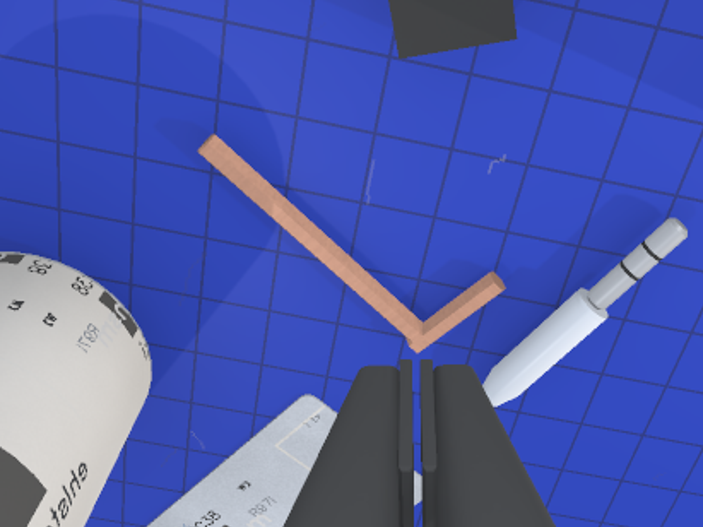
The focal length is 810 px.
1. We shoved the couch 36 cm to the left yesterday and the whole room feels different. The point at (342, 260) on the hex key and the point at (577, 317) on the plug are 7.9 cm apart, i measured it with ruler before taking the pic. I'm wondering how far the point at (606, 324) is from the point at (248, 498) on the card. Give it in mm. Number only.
160
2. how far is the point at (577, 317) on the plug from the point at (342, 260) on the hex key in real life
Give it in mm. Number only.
79
